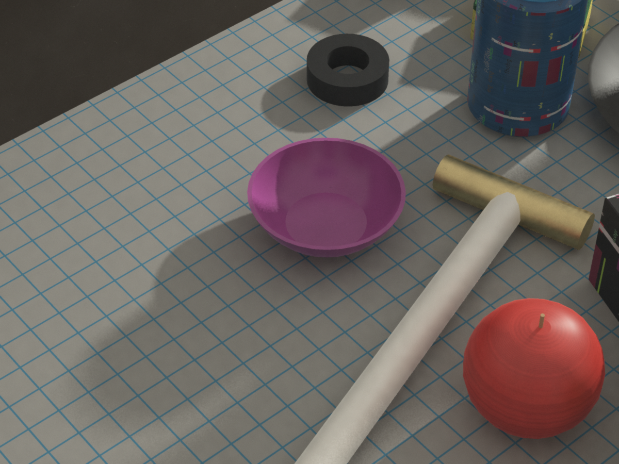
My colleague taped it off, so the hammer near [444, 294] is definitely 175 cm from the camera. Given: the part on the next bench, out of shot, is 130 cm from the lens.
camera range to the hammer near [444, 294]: 175 cm
